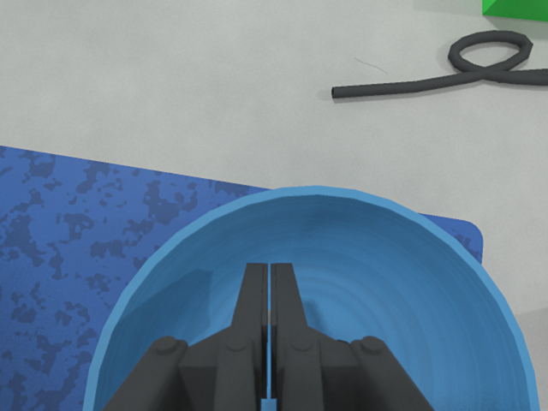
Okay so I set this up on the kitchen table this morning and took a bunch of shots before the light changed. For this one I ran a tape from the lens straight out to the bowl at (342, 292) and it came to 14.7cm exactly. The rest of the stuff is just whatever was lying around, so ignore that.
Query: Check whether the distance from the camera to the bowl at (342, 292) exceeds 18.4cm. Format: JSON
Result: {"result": false}
